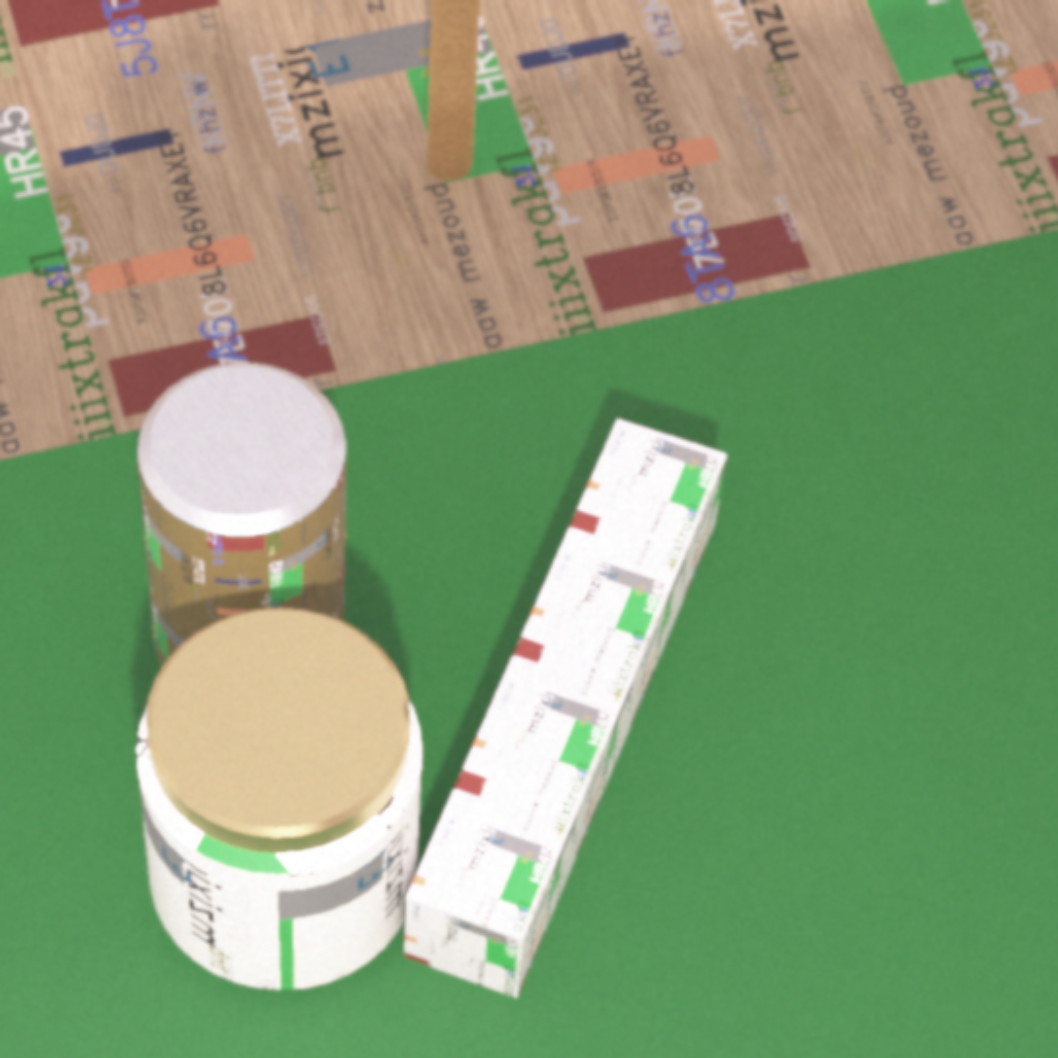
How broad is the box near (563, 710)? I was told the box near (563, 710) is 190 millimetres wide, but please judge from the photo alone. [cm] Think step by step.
Depth ≈ 115.4 cm
Edges: (502, 678), (627, 731)
Span in the image = √((627 − 502)² + (731 − 678)²) = 136 px
Focal length ≈ 3490 px
True span = depth × span in the image / focal length = 115.4 × 136 / 3490 = 4.5 cm
